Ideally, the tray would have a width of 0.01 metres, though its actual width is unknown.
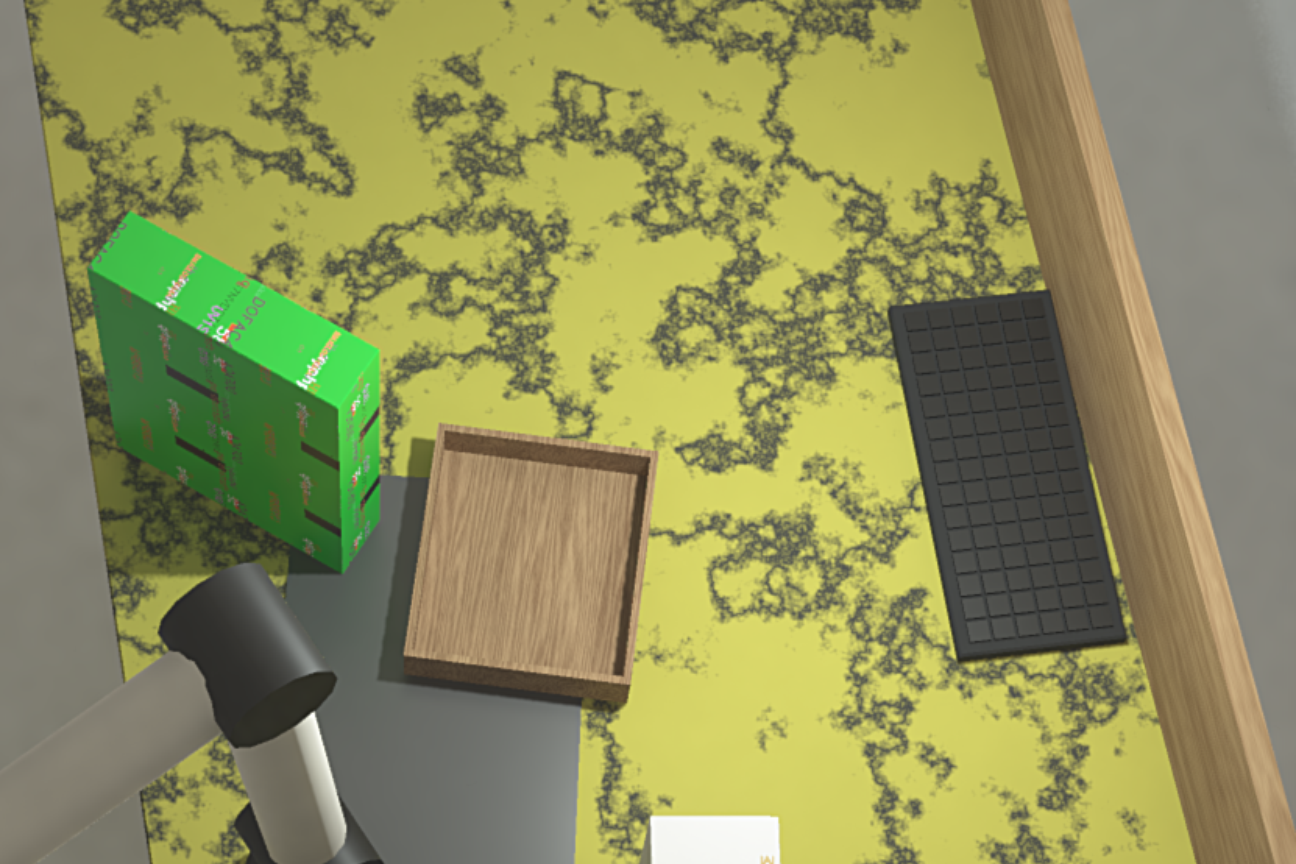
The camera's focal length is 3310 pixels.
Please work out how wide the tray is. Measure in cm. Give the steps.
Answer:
Distance from the camera ≈ 252.3 cm
Edge pixels: (421, 548), (643, 577)
Apparent size = √((643 - 421)² + (577 - 548)²) = 224 px
Physical size = distance from the camera × apparent size / focal length = 252.3 × 224 / 3310 = 17.1 cm
